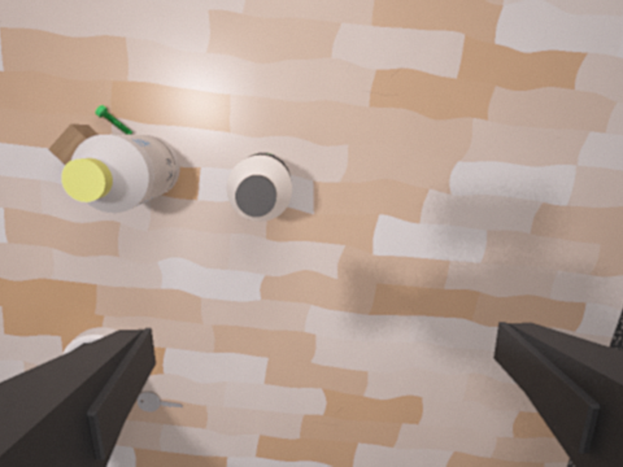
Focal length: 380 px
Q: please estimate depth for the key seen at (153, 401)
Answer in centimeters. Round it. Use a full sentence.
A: In camera coordinates, the key seen at (153, 401) has a depth of 45 centimeters.
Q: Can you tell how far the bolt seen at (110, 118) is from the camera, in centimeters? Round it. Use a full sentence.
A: Relative to the camera, the bolt seen at (110, 118) sits at a depth of 36 centimeters.
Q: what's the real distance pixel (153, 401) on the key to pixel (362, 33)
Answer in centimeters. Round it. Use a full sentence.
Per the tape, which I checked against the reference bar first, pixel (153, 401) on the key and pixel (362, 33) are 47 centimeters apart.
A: The 3D distance between pixel (153, 401) on the key and pixel (362, 33) comes to 47 centimeters.
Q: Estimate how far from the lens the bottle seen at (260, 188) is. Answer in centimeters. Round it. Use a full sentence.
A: Along the camera's viewing axis, the bottle seen at (260, 188) is 27 centimeters out.
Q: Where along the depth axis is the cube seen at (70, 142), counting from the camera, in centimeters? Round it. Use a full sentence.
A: The z-distance from the camera to the cube seen at (70, 142) is 34 centimeters.
